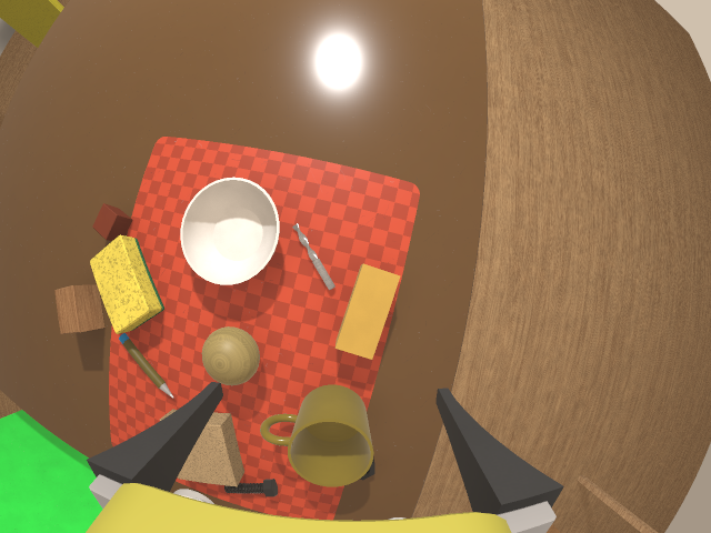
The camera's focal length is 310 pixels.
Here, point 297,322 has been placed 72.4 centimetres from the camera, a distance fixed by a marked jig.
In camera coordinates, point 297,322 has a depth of 72.4 centimetres.
